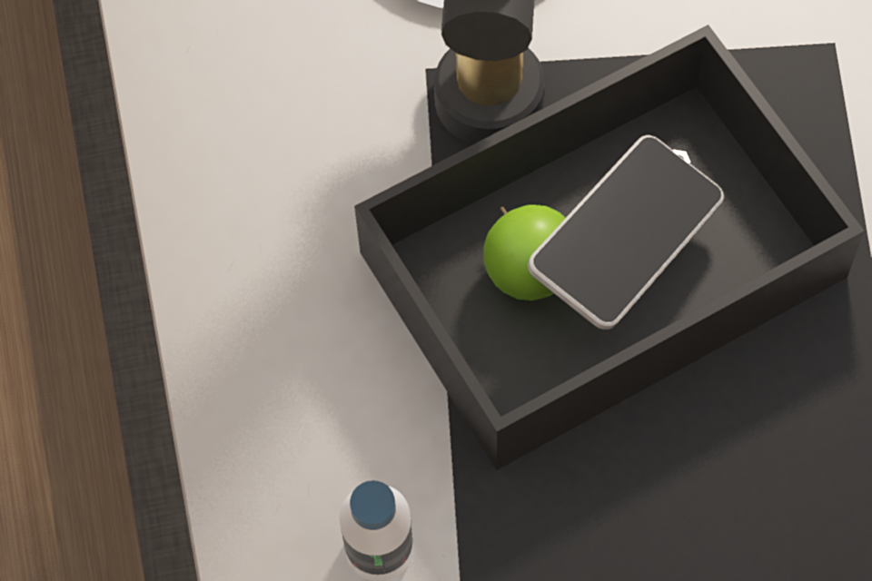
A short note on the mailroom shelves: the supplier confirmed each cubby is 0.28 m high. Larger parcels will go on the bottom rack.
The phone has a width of 0.08 m.
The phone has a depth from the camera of 1.46 m.
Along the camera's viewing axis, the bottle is 1.35 m out.
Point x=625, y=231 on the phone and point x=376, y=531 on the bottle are 0.29 m apart.
